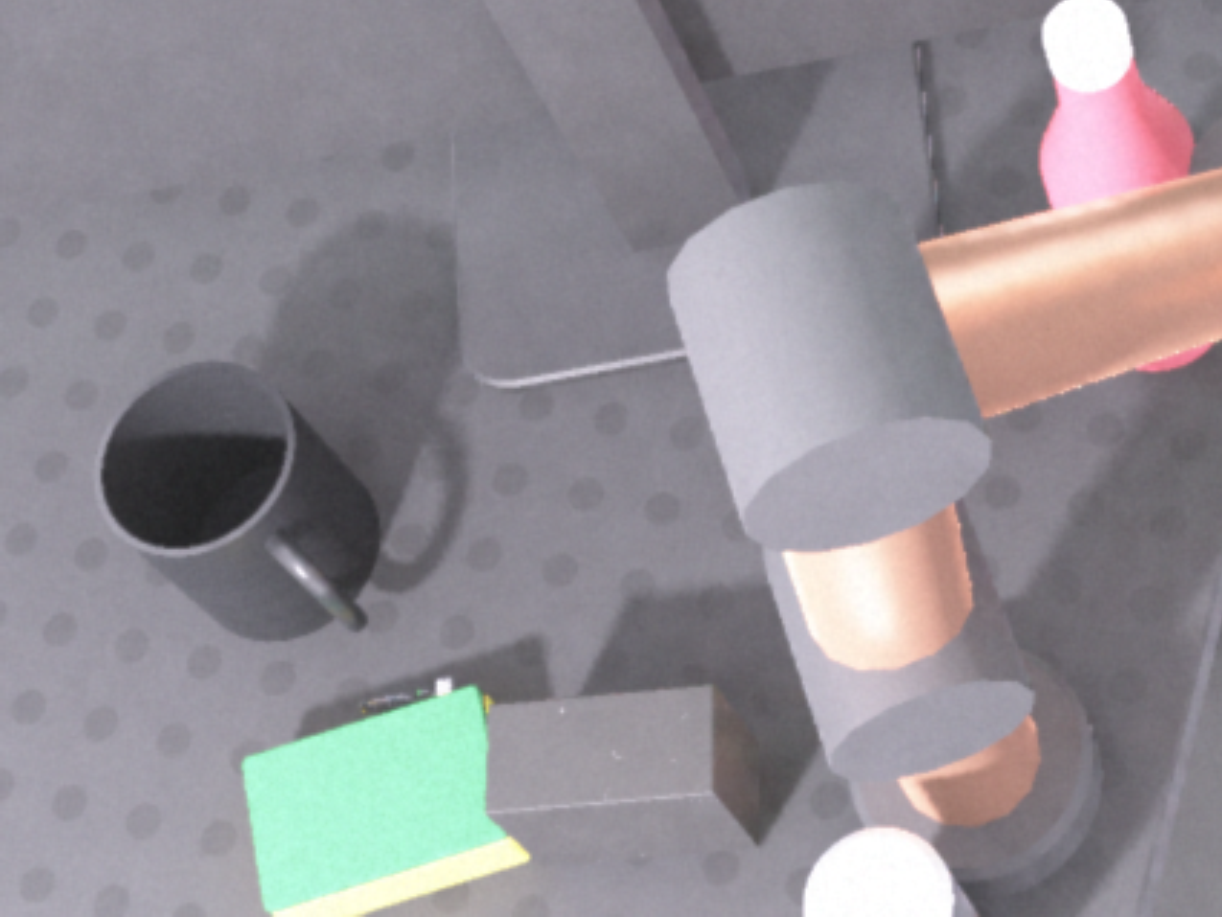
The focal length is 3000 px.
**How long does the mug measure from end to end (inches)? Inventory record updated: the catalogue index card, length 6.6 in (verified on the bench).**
5.4

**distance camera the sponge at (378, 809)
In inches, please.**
47.6

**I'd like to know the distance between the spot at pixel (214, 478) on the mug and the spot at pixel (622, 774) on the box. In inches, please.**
10.7

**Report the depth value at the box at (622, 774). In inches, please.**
45.4

